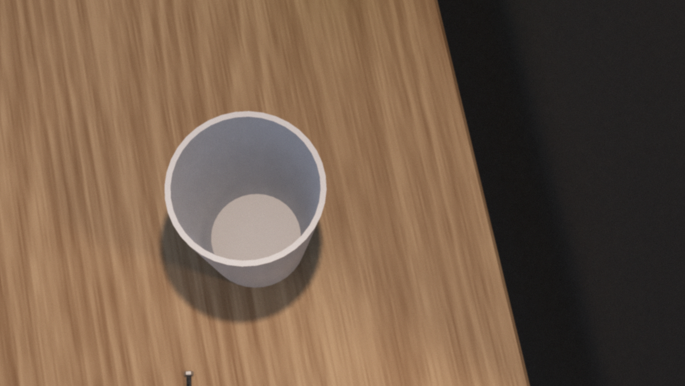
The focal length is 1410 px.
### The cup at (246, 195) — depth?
approx. 82 centimetres

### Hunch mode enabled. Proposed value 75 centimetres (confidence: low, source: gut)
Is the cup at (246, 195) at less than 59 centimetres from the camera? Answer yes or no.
no

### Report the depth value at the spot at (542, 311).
approx. 93 centimetres

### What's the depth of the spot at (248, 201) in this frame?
approx. 82 centimetres

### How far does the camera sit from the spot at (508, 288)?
approx. 105 centimetres

